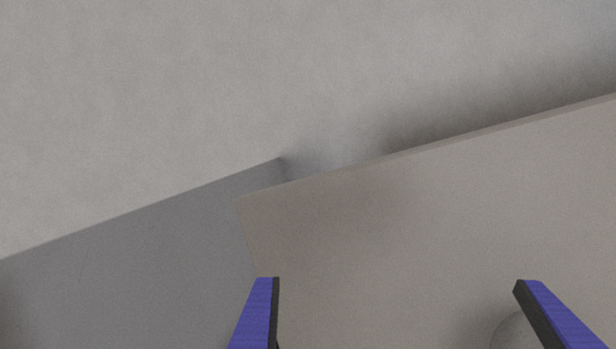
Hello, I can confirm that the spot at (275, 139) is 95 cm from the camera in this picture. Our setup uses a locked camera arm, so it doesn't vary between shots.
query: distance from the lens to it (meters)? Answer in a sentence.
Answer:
Measured from the camera, the spot at (275, 139) is 0.95 m away.
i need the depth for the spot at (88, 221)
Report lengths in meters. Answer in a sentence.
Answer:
The spot at (88, 221) sits 1.092 m from the camera.
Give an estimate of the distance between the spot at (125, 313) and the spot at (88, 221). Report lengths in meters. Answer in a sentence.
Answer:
A string stretched from the spot at (125, 313) to the spot at (88, 221) would measure 0.837 m.
